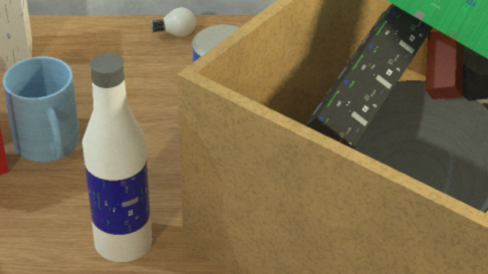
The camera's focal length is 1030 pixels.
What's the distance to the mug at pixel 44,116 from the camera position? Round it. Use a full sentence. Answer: In camera coordinates, the mug at pixel 44,116 has a depth of 113 cm.
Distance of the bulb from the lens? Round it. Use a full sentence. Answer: The distance between the lens and the bulb is 131 cm.
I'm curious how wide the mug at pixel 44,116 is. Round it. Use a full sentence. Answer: In reality, the mug at pixel 44,116 is 8 cm wide.
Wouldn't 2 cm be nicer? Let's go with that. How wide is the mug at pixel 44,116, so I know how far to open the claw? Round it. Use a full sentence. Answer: The span of the mug at pixel 44,116 from edge to edge is 8 cm.
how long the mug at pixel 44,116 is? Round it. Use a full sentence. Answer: The span of the mug at pixel 44,116 along its longest direction is 12 cm.
